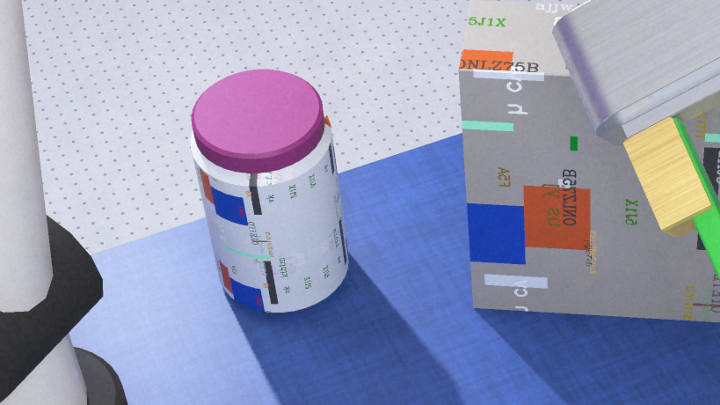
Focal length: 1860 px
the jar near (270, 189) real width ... 7.8 cm
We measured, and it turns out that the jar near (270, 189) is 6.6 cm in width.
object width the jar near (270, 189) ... 6.6 cm
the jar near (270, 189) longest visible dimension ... 12.4 cm
